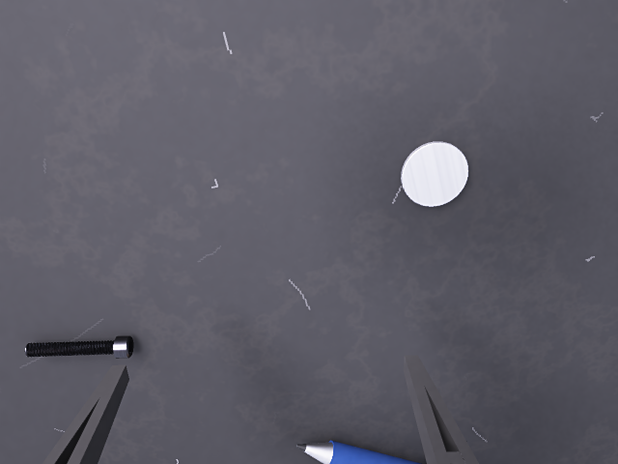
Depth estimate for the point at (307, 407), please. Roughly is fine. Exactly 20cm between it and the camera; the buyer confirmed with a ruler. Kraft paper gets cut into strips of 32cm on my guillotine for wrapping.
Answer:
20cm
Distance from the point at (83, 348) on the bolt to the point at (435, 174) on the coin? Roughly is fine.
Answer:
approximately 13cm
